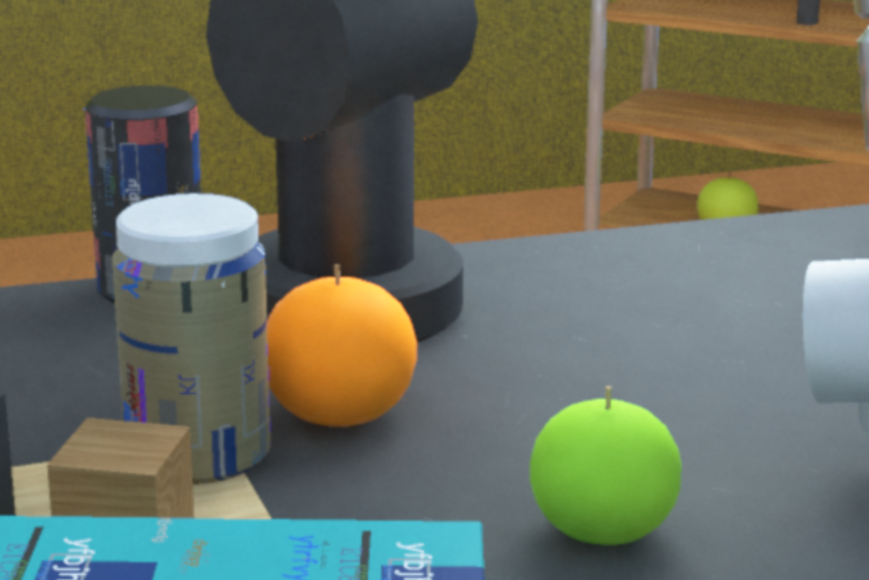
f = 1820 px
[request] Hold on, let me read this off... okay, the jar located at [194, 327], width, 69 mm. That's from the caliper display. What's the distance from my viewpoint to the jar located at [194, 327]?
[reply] 830 mm
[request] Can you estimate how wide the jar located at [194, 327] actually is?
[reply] 69 mm
